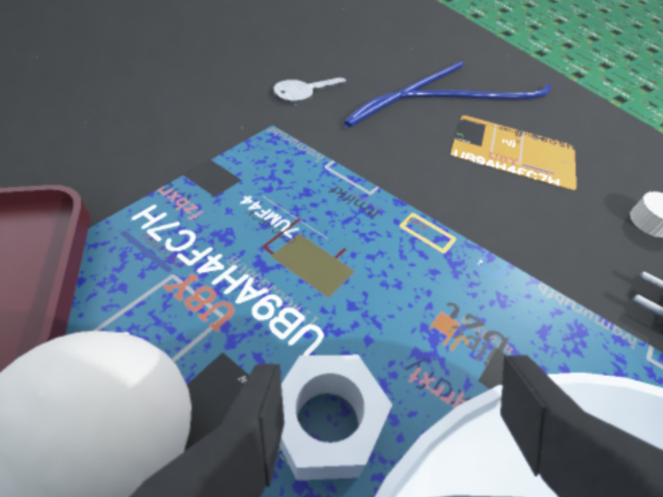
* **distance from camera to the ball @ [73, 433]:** 10.4 cm.
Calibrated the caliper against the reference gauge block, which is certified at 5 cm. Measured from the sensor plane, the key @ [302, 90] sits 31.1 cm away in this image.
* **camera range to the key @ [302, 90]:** 31.1 cm.
